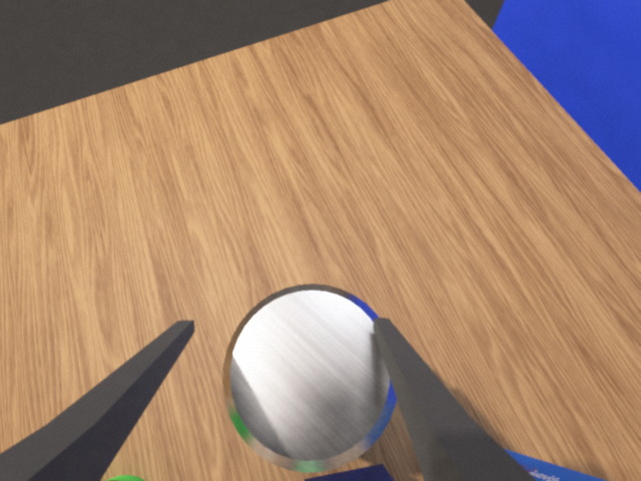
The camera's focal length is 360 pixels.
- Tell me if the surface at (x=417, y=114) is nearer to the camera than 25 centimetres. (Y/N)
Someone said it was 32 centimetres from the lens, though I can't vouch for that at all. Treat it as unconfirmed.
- N
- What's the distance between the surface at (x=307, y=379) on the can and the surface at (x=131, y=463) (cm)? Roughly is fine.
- 18 centimetres
